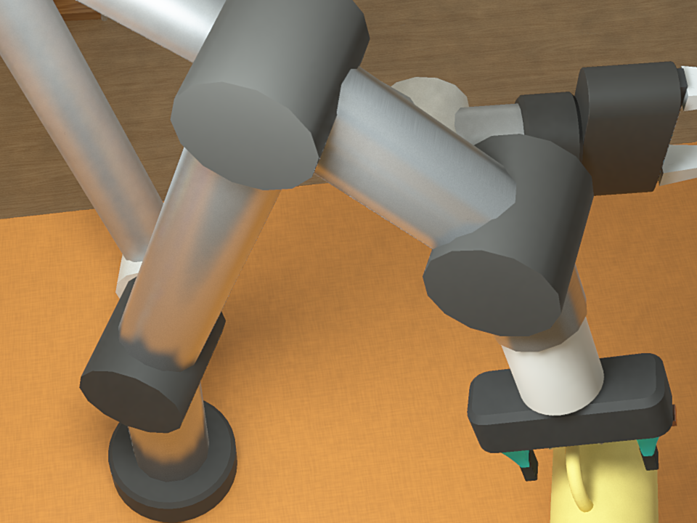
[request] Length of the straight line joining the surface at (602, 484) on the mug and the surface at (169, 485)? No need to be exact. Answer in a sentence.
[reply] Going straight from the surface at (602, 484) on the mug to the surface at (169, 485) covers 38 centimeters.
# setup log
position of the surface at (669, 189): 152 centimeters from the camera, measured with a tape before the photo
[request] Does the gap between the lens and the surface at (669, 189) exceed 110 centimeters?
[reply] Yes.
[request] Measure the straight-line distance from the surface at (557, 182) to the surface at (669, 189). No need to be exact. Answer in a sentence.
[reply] In the real scene, the surface at (557, 182) and the surface at (669, 189) are separated by 67 centimeters, point to point.
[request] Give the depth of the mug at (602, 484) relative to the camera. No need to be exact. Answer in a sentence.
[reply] The mug at (602, 484) has a depth from the camera of 106 centimeters.
